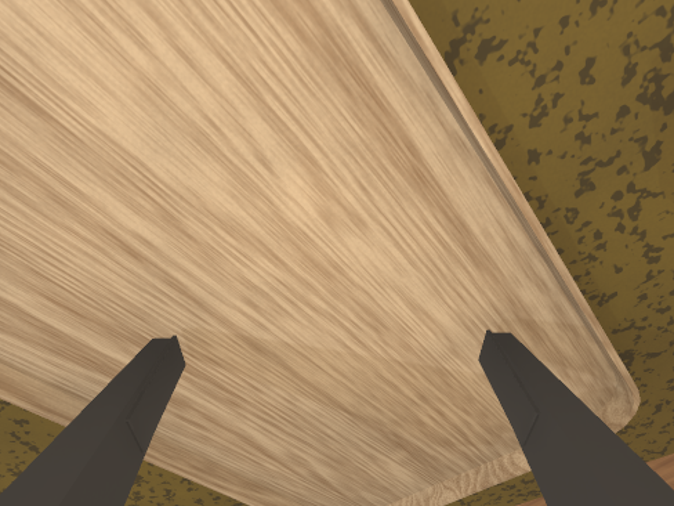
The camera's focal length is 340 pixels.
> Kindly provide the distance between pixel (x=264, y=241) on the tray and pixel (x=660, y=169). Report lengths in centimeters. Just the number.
10.5
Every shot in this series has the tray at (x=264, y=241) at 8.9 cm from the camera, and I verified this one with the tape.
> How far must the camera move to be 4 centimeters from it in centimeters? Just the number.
4.9
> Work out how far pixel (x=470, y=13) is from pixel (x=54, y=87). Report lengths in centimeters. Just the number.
8.6
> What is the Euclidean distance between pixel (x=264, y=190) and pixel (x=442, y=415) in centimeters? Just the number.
11.2
